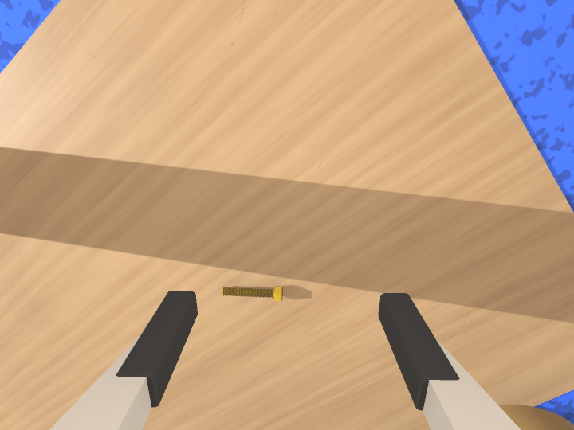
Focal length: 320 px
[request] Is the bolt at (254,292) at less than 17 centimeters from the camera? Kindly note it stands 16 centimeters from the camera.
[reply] yep
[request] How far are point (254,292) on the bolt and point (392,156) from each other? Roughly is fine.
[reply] around 9 centimeters
